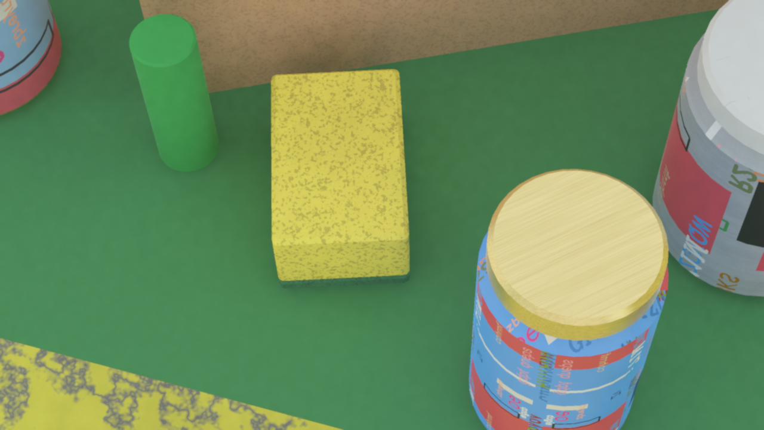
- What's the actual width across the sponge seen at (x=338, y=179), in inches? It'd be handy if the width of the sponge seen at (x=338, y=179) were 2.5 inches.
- The width across the sponge seen at (x=338, y=179) works out to 2.2 inches.
